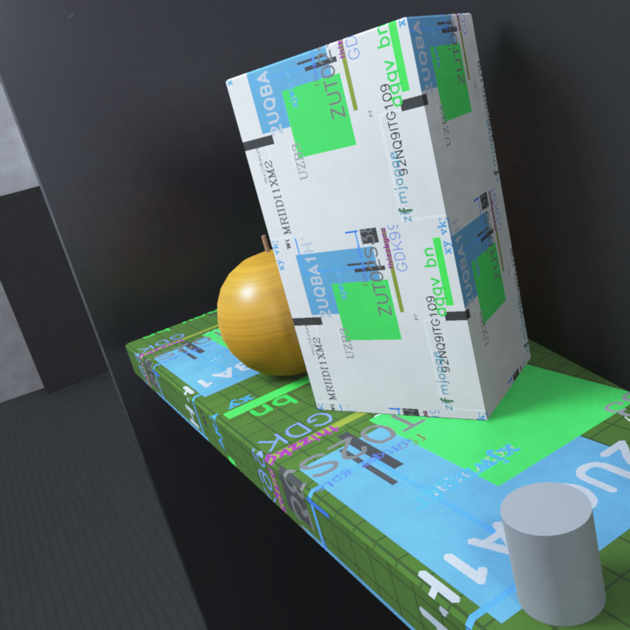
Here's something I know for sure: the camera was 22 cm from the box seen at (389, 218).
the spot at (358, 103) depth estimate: 21 cm.
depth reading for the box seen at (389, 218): 22 cm.
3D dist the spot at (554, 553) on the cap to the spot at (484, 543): 3.9 cm.
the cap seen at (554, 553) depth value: 13.3 cm.
